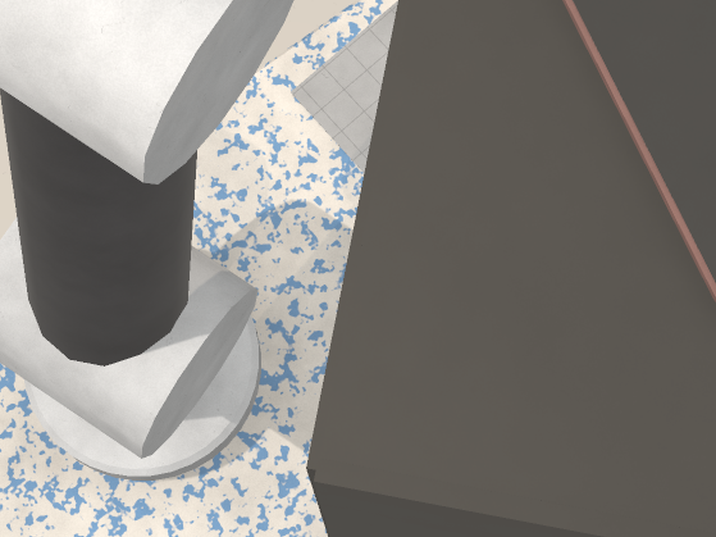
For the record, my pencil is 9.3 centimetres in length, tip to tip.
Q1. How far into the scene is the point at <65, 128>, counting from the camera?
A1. approximately 87.4 centimetres

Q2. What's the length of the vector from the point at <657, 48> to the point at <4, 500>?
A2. approximately 71.6 centimetres

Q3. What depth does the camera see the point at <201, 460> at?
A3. approximately 142.2 centimetres

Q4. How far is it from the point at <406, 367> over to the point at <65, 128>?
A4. approximately 16 centimetres

